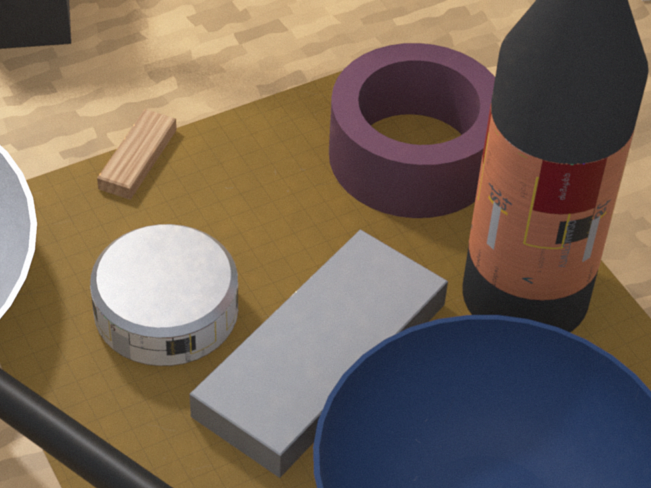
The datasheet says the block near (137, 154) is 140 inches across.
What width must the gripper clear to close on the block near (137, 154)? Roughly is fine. I think there's been a mix-up: it looks like 1 inch, not 140 inches.
